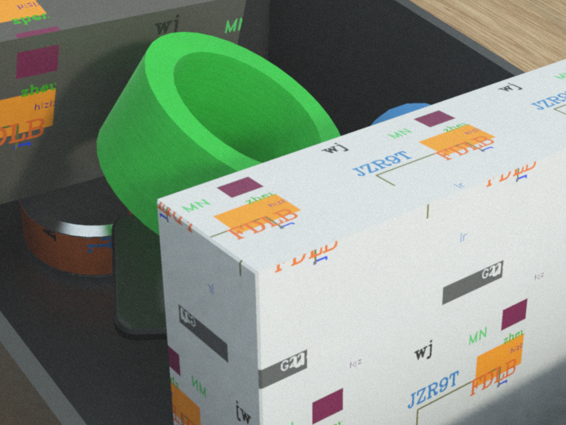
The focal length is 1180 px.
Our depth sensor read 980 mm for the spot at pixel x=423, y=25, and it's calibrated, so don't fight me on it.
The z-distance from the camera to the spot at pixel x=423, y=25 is 980 mm.
